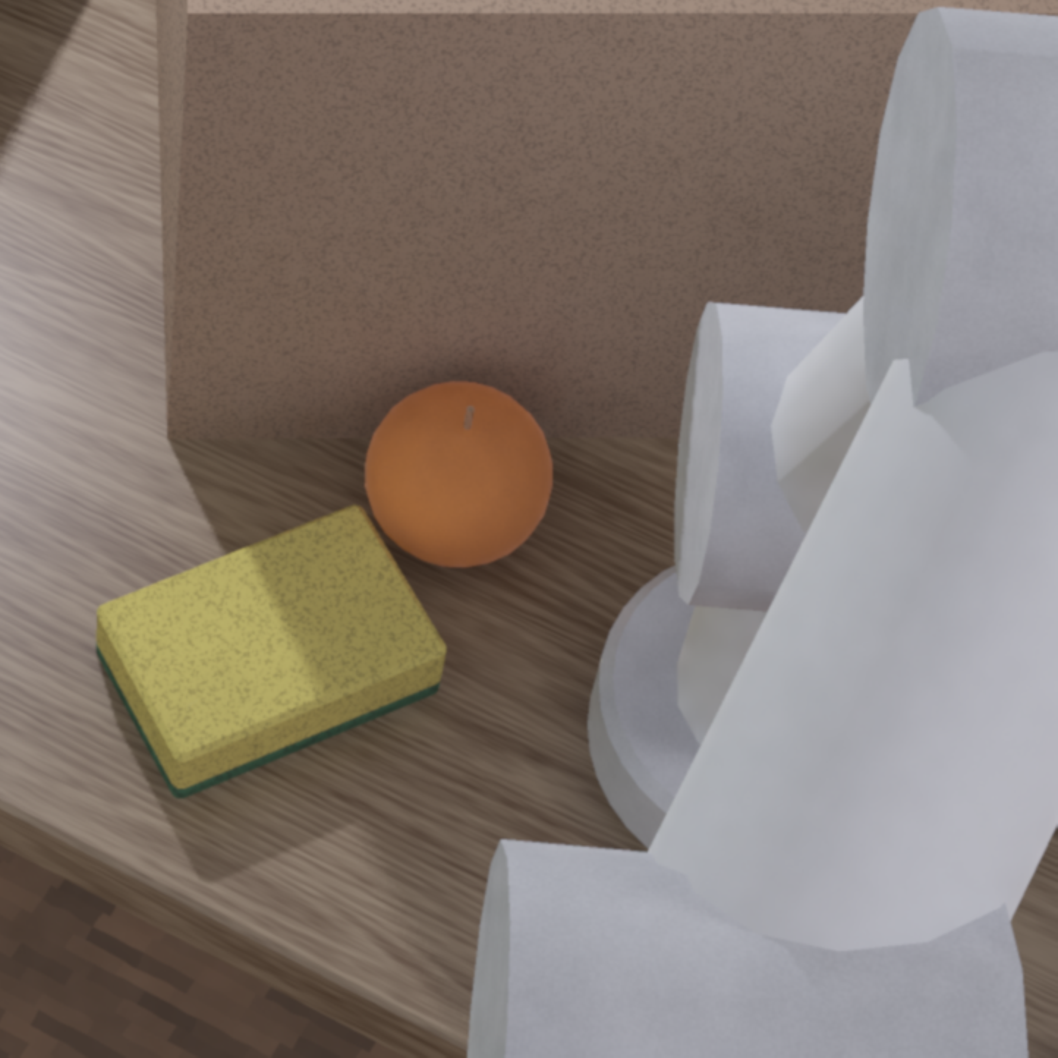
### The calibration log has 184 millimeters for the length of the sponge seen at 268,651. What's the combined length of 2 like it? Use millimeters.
368 millimeters

